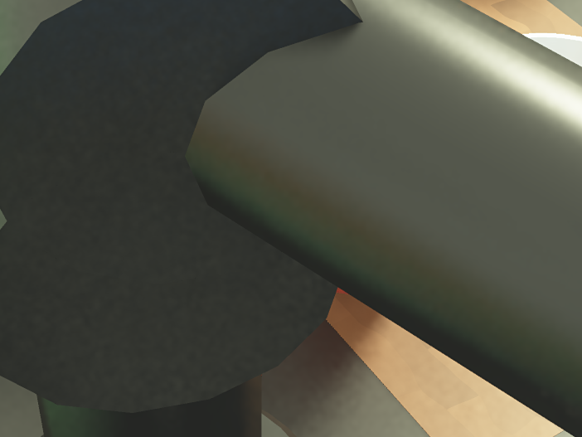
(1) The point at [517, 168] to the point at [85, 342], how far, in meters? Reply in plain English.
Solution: Estimated: 0.117 meters.
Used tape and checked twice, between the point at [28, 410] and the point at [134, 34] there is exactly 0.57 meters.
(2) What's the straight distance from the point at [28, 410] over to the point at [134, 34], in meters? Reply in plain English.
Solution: According to the information above, 0.57 meters.
